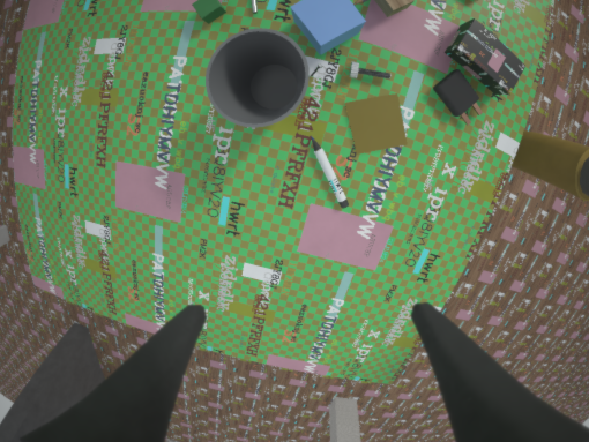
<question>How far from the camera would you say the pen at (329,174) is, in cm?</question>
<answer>Roughly 34.8 cm from the viewpoint.</answer>
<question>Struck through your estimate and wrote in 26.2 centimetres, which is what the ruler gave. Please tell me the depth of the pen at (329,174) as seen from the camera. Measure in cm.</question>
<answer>It's 26.2 cm, as stated.</answer>
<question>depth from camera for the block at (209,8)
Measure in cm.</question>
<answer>It's 20.1 cm away.</answer>
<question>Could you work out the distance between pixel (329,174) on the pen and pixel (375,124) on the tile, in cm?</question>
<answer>Straight line: 6.3 cm.</answer>
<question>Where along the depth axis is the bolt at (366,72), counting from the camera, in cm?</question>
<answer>22.5 cm.</answer>
